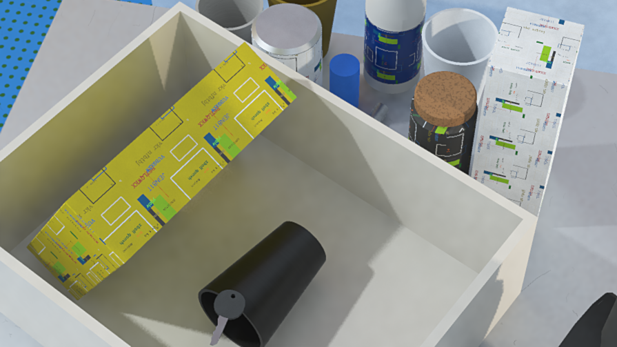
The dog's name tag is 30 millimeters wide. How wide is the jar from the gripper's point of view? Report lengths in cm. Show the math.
Distance ≈ 108.4 cm
Edge pixels: (410, 115), (475, 125)
Size in the image = √((475 - 410)² + (125 - 115)²) = 66 px
Focal length ≈ 1230 px
True size = distance · size in the image / focal length = 108.4 · 66 / 1230 = 5.8 cm
